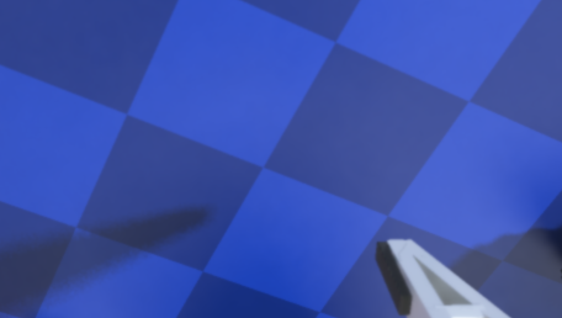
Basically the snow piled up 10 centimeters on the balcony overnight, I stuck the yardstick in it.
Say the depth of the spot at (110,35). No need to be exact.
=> Somewhere near 15 centimeters.
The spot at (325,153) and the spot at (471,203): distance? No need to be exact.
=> The distance is about 4 centimeters.
